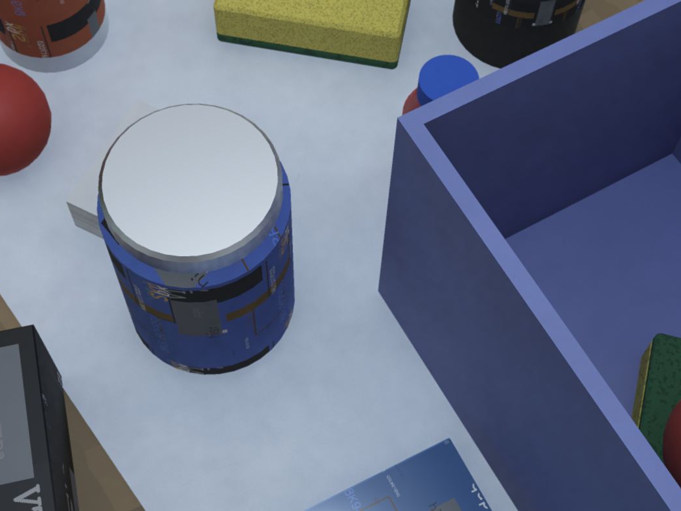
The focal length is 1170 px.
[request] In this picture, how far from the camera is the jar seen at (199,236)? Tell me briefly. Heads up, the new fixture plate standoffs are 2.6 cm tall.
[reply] Roughly 50.5 cm from the viewpoint.
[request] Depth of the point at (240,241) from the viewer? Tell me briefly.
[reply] Somewhere near 50.4 cm.
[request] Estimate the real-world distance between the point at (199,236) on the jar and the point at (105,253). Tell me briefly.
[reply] Somewhere around 15.9 cm.
